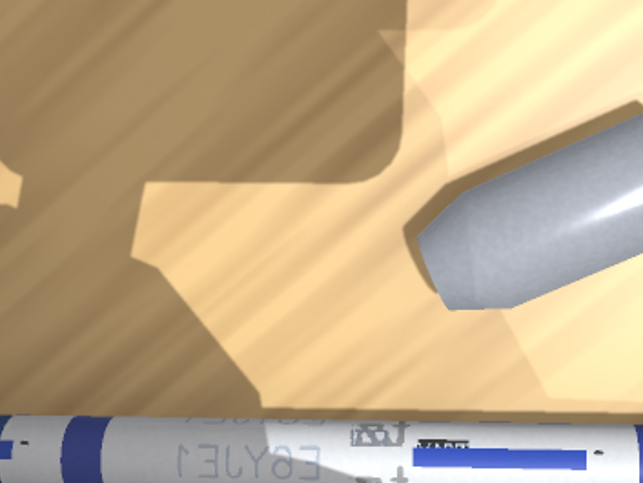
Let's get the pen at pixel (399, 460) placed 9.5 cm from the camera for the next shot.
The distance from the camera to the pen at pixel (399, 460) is 12.5 cm.
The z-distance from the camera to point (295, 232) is 13.2 cm.
